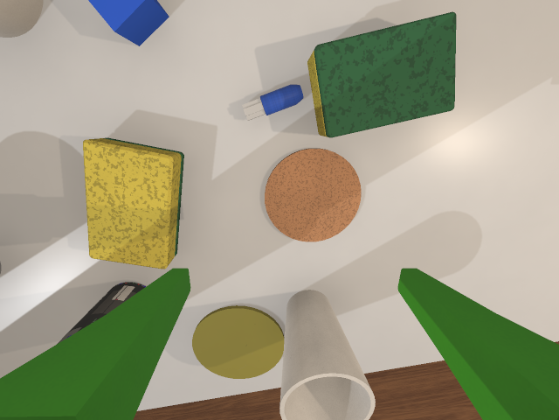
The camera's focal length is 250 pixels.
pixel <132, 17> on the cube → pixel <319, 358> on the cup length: 25 cm.
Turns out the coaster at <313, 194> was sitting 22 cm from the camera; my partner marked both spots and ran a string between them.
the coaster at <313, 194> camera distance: 22 cm.
